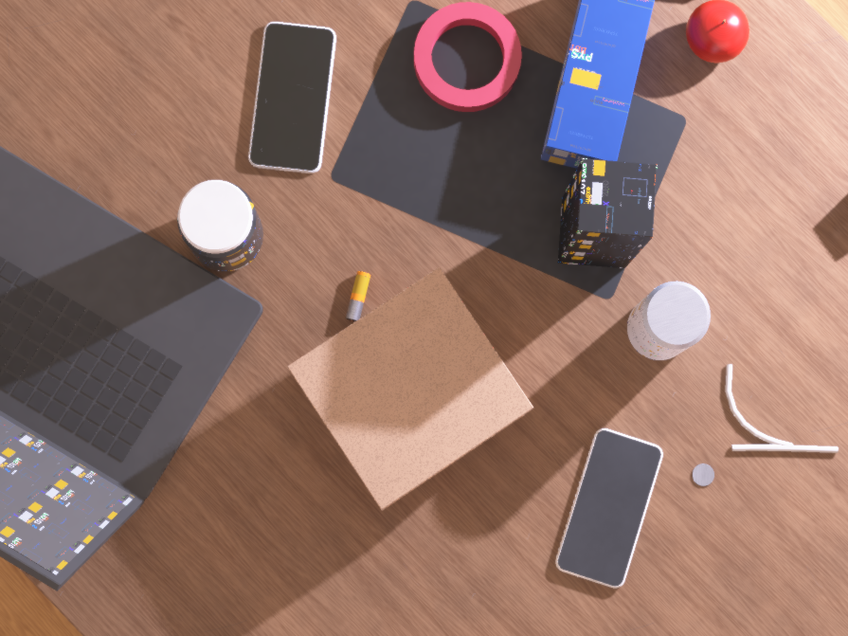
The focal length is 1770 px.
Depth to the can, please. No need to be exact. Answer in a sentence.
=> That's 1.7 m.
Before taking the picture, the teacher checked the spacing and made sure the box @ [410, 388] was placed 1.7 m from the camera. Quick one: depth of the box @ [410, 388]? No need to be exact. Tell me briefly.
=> 1.7 m.
